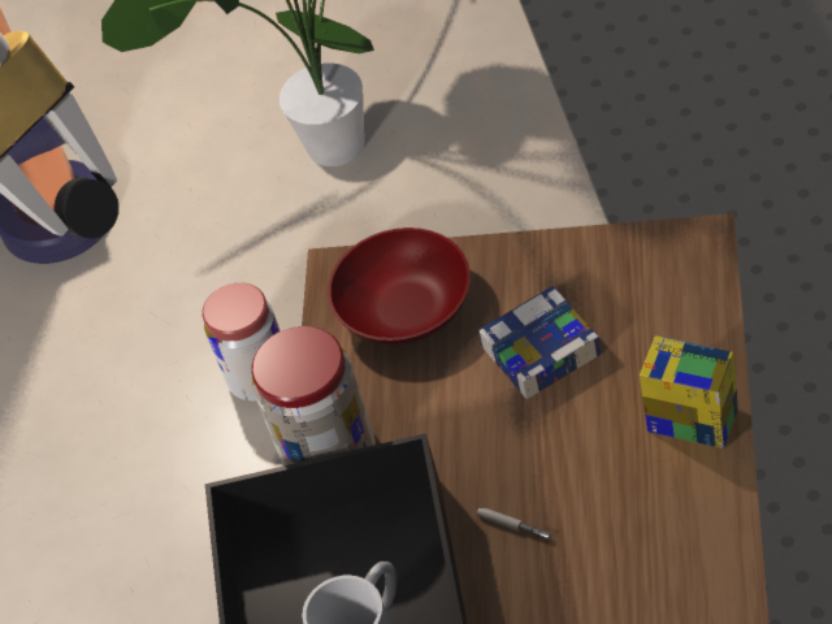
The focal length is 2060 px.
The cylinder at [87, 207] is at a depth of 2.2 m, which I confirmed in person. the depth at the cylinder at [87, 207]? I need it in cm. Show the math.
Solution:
Depth ≈ 220.0 cm (your figure)
Answer: 220.0 cm
